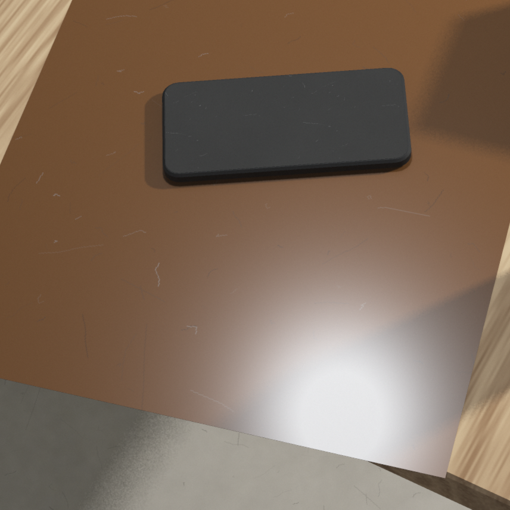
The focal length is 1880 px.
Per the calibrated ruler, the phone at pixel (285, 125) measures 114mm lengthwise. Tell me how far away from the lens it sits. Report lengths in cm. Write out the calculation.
Real span ≈ 11.4 cm, as given
Opposite edges: (163, 133), (407, 116)
Apparent span = √((407 − 163)² + (133 − 116)²) = 245 px
Depth = focal length × real span ÷ apparent span = 1880 × 11.4 ÷ 245 = 87.5 cm
